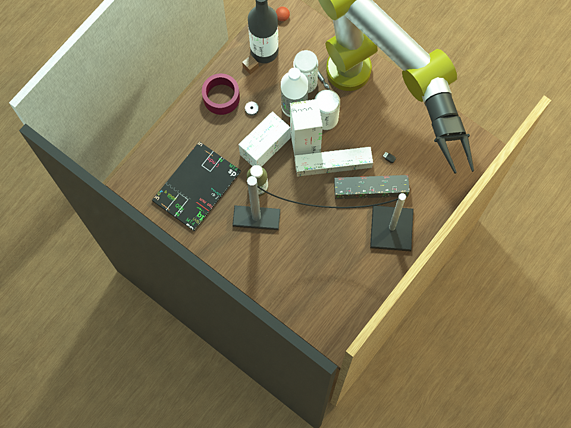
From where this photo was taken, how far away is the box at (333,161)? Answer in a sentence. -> Measured from the camera, the box at (333,161) is 8.8 ft away.
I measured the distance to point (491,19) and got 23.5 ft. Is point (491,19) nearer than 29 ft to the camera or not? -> yes
